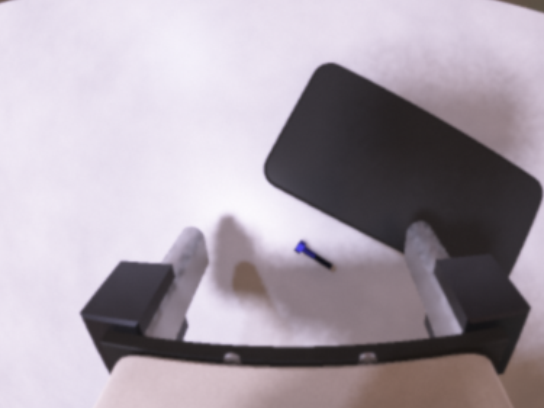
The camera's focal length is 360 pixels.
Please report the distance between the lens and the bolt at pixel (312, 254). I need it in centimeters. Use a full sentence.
The distance between the lens and the bolt at pixel (312, 254) is 18.4 centimetres.
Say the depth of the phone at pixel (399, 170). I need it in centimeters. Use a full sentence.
The phone at pixel (399, 170) is at a depth of 17.4 centimetres.
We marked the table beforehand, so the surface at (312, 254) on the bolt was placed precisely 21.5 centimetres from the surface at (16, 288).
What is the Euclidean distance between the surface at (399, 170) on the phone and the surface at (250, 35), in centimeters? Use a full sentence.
Measured point to point, the surface at (399, 170) on the phone and the surface at (250, 35) are 11.3 centimetres apart.
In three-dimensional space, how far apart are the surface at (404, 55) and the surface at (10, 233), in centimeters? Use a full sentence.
Taking depth into account, the surface at (404, 55) and the surface at (10, 233) are 28.8 centimetres apart.
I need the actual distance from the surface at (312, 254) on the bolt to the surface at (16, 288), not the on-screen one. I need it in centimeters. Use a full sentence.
From the surface at (312, 254) on the bolt to the surface at (16, 288) it is 21.5 centimetres.
